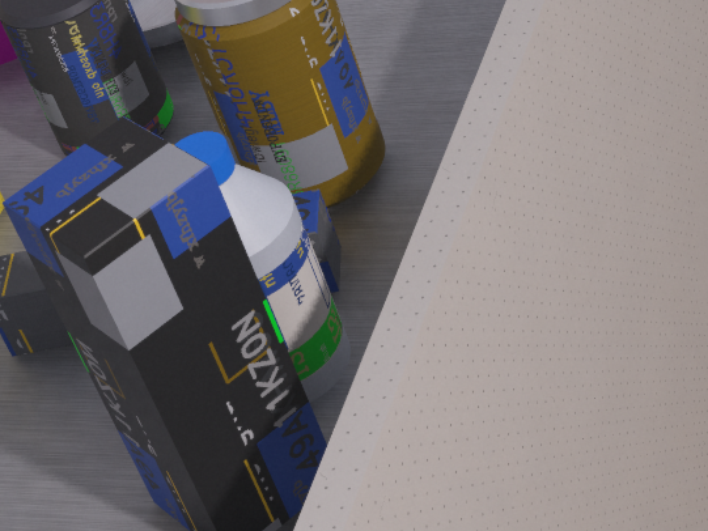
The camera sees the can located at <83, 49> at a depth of 46 in.
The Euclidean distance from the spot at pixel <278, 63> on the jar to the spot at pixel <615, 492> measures 11 in.
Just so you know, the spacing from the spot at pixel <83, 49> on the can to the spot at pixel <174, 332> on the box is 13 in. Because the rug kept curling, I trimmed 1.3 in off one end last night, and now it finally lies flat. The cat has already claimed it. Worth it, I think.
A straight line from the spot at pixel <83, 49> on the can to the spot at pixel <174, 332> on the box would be 13 in long.
